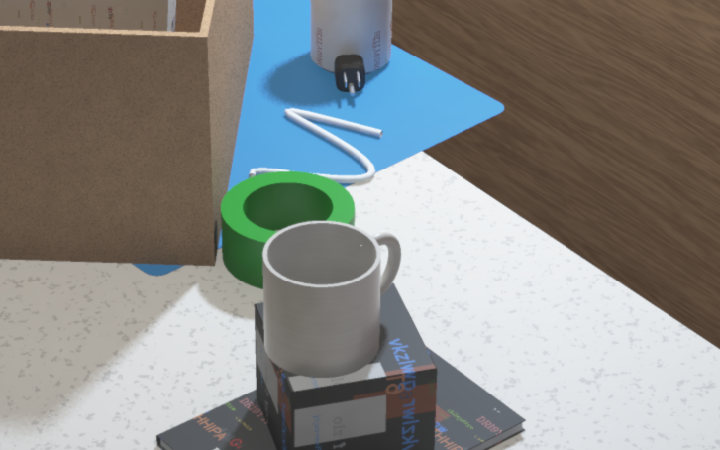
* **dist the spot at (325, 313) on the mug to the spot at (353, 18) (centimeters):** 61
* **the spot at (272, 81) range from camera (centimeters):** 220
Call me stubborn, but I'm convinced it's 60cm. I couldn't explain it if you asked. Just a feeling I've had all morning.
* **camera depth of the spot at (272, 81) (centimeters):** 220
